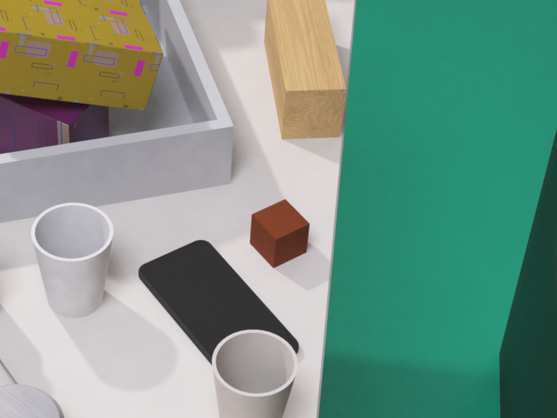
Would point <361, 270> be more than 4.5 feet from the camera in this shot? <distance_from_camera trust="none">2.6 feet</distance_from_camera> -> Yes.
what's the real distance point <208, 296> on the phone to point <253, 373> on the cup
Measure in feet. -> 0.4 feet.
